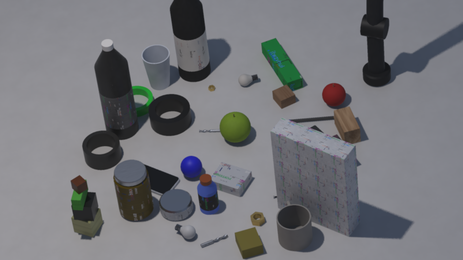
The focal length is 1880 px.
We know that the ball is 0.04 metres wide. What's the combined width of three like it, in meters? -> 0.12 m
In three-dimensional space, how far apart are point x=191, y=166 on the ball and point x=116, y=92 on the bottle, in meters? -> 0.2 m
